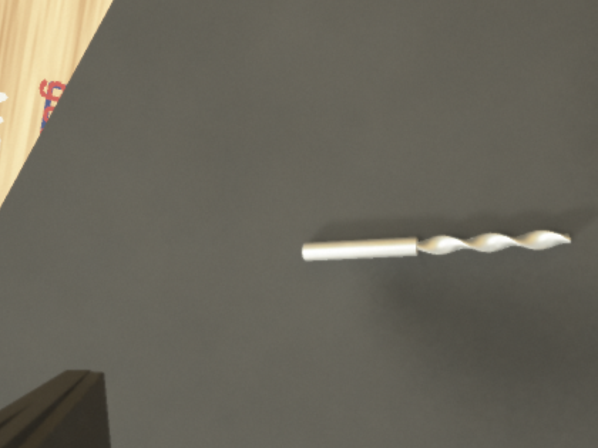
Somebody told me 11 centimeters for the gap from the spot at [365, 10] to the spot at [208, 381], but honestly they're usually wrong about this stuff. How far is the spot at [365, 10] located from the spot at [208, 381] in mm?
132 millimetres
